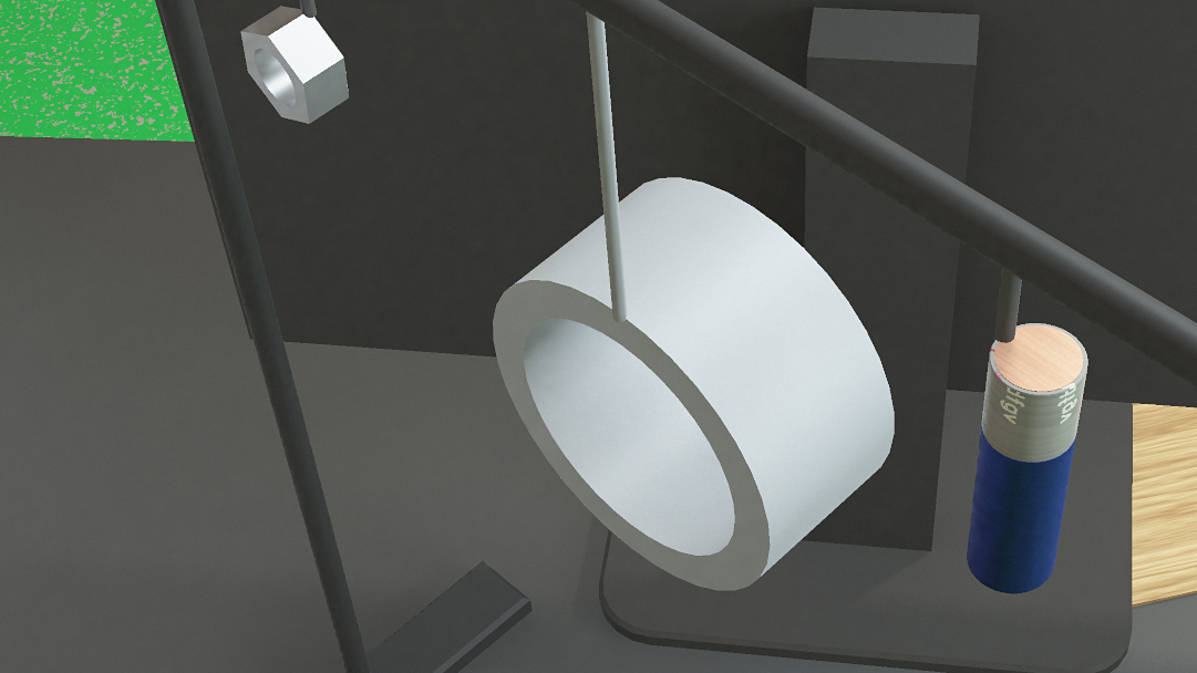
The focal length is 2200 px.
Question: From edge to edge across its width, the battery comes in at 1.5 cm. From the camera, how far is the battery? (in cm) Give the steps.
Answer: True size = 1.5 cm, as given
Opposite edges: (978, 452), (1071, 464)
Apparent size = √((1071 − 978)² + (464 − 452)²) = 94 px
Distance = focal length × true size ÷ apparent size = 2200 × 1.5 ÷ 94 = 35.1 cm
